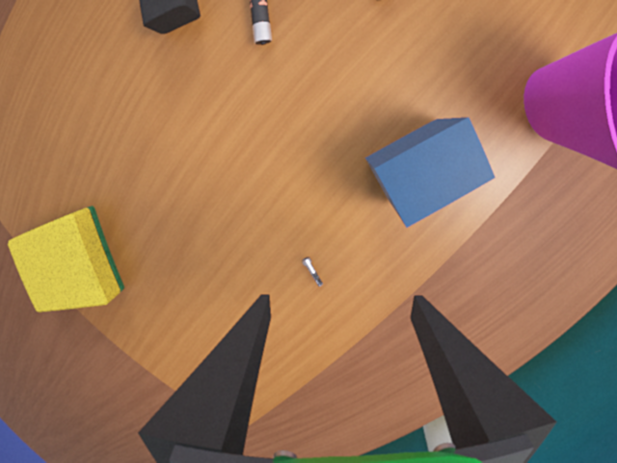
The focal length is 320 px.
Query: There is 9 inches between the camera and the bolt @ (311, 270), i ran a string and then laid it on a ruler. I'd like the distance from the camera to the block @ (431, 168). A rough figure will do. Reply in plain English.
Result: 6 inches from the camera.
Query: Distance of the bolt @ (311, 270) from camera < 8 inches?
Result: No
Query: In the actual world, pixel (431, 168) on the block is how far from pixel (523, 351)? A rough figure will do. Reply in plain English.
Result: 9 inches
